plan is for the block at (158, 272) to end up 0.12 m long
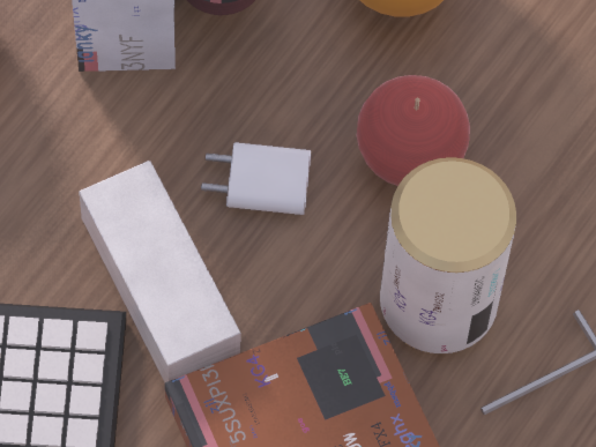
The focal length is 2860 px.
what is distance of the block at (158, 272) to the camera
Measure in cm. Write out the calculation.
True size ≈ 11.9 cm
Edges: (111, 178), (206, 365)
Apparent size = √((206 - 111)² + (365 - 178)²) = 210 px
Distance from the camera = focal length × true size / apparent size = 2860 × 11.9 / 210 = 162.1 cm
